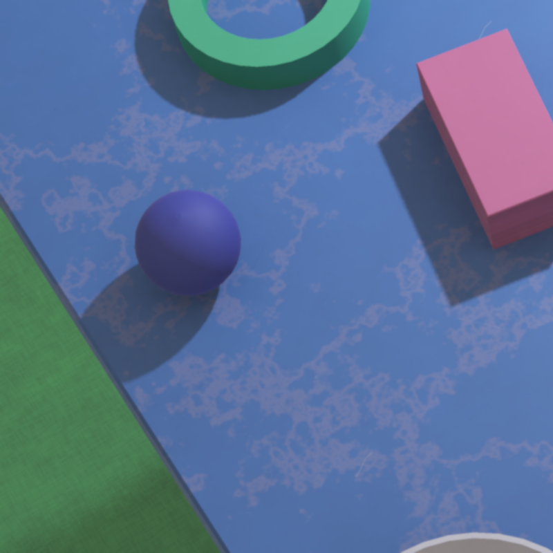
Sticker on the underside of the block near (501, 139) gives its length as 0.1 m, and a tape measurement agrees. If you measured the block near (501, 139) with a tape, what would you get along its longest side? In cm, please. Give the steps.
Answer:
True span = 10.0 cm (as stated)
Answer: 10.0 cm
